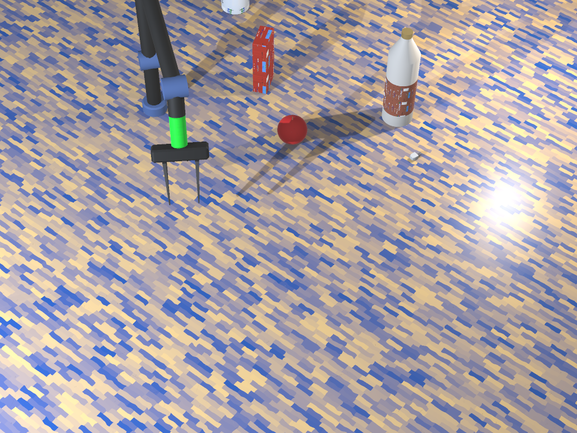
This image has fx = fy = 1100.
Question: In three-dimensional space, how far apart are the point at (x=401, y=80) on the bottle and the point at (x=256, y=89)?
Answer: approximately 0.45 metres

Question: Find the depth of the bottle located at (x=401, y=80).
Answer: approximately 2.99 metres

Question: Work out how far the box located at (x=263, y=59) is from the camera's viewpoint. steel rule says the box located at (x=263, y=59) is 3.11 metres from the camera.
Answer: 3.11 metres

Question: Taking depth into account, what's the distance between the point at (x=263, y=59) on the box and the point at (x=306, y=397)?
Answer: approximately 1.04 metres

